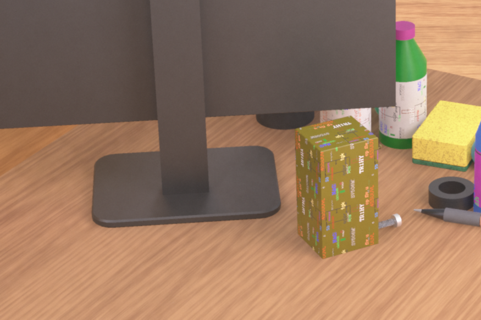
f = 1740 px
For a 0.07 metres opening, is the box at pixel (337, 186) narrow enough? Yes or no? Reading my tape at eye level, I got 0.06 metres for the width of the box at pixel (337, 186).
Yes.

